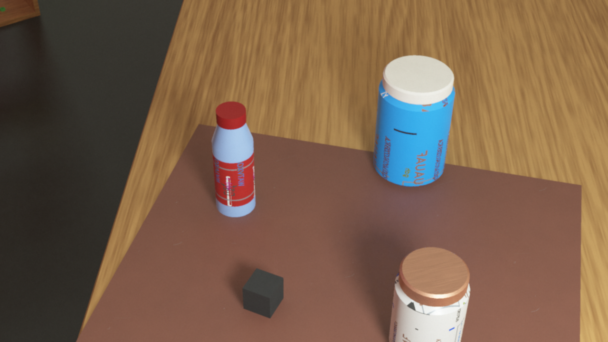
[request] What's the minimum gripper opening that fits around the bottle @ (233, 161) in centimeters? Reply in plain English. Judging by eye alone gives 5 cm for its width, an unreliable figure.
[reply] Somewhere near 4.1 centimetres.
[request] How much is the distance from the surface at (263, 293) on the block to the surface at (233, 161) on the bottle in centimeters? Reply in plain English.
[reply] Estimated: 14.6 centimetres.
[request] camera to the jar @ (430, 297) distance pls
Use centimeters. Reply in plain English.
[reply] I'd say 73 centimetres.
